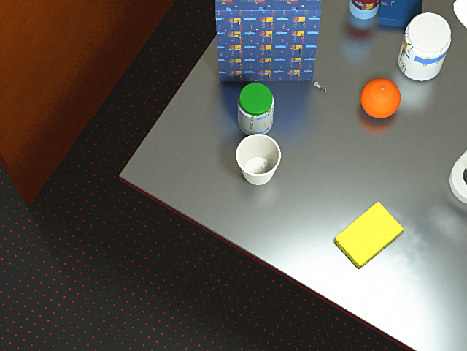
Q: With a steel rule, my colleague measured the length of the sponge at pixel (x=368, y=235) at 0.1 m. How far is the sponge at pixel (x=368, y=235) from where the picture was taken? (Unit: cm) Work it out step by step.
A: Physical span: about 10.0 cm (given)
Edges: (345, 255), (391, 215)
Span in the image = sqrt((391 - 345)^2 + (255 - 215)^2) = 61 px
Focal length: about 1180 px
Distance = focal length * physical span / span in the image = 1180 * 10.0 / 61 = 193.4 cm
